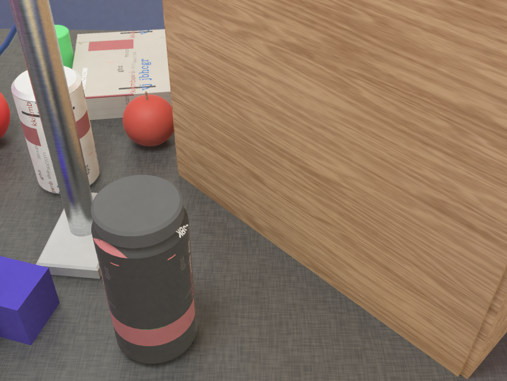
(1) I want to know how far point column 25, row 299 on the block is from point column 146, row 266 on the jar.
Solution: ~13.3 cm.
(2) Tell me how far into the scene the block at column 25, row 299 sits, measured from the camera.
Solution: ~46.7 cm.
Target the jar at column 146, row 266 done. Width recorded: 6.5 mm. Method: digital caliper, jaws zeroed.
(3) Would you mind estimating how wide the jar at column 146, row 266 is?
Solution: 6.5 mm can't be right. It looks like about 6.5 cm.
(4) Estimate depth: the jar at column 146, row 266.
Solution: ~39.7 cm.
